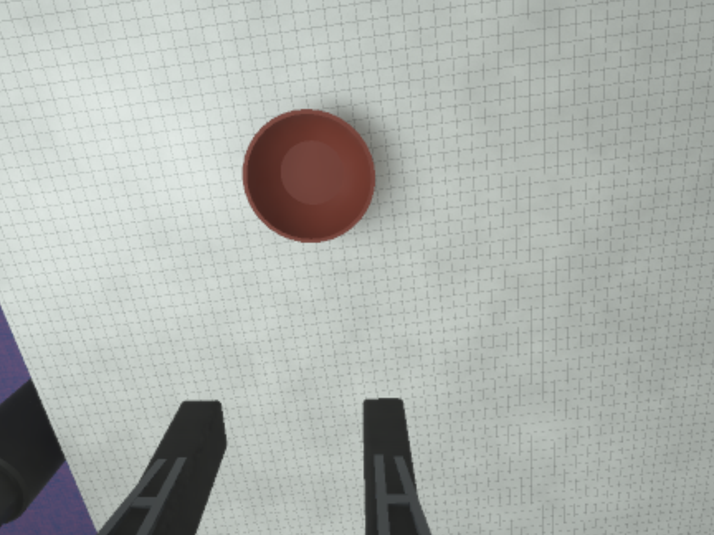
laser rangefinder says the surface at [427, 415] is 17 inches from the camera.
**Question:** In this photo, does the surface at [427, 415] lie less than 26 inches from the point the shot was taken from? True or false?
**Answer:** True

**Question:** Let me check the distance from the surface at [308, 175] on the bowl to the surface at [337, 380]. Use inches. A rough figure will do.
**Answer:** 7 inches

